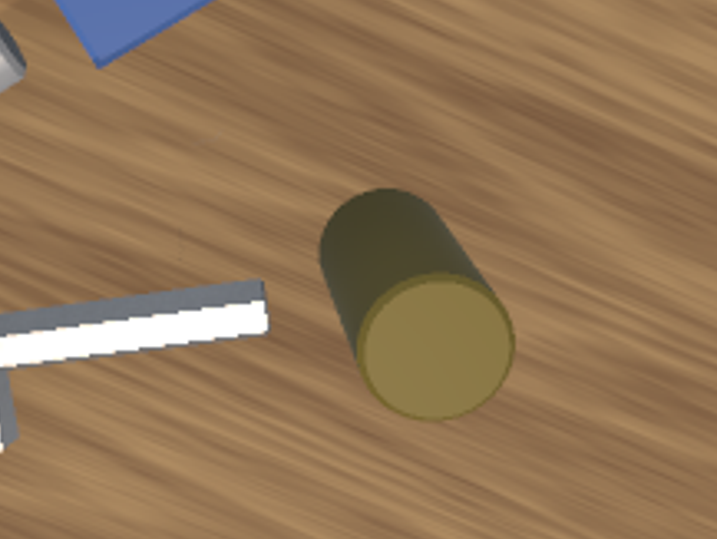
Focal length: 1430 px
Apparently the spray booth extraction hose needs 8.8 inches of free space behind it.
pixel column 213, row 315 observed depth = 7.9 inches
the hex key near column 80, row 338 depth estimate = 7.9 inches
